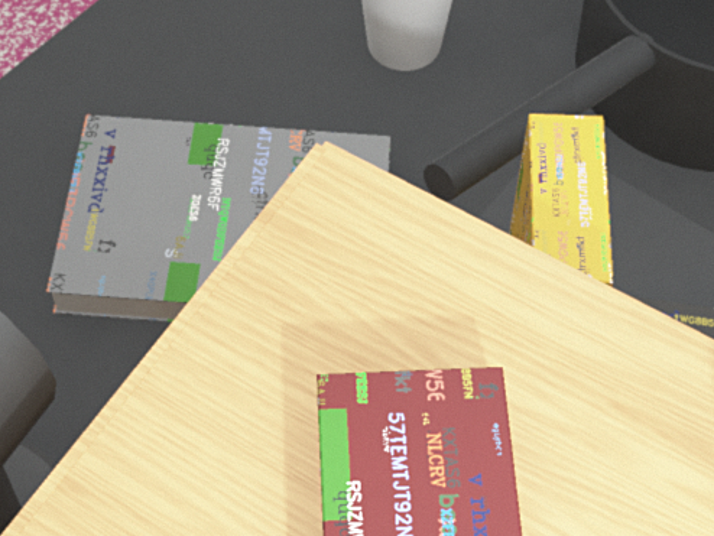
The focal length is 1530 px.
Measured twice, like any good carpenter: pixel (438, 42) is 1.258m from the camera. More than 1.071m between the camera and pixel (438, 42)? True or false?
True.

